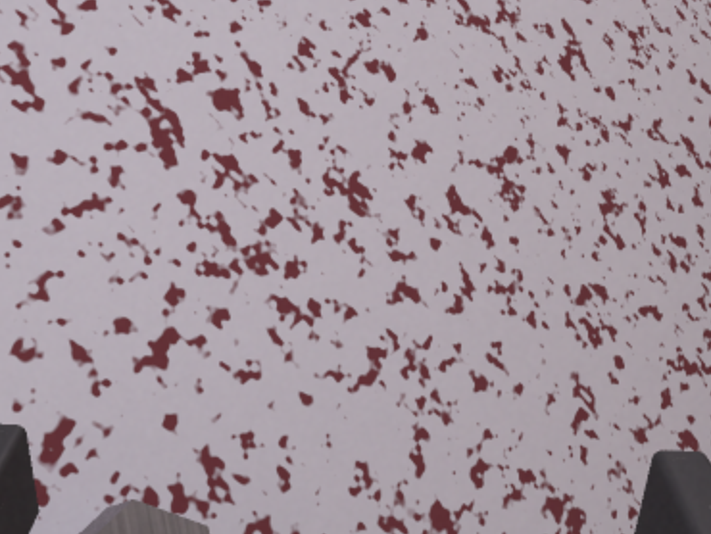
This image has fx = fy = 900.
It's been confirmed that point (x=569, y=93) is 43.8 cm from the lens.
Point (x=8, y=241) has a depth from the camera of 25.7 cm.
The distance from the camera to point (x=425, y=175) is 36.4 cm.
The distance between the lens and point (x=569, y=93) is 43.8 cm.
